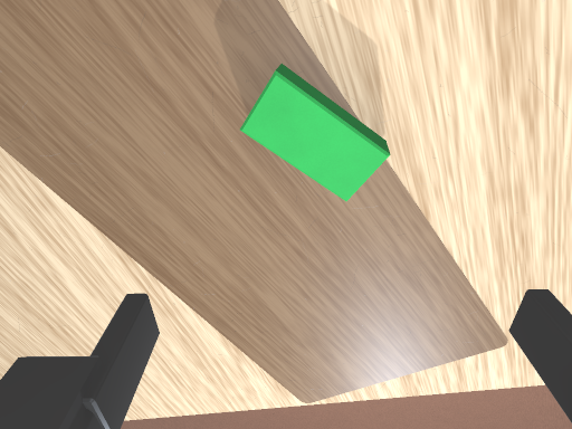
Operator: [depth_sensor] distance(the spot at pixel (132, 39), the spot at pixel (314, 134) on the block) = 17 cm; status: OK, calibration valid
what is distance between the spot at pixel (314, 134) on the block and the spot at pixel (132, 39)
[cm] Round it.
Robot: 17 cm.
